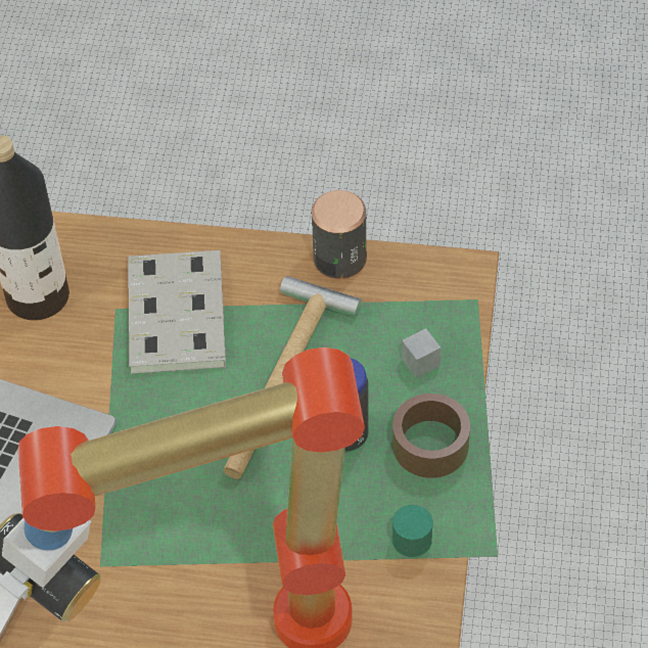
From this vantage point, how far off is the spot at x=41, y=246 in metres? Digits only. 2.46
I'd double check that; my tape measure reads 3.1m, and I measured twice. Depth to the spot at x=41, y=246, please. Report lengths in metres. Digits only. 3.1
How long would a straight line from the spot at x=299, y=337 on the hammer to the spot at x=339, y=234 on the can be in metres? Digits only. 0.19
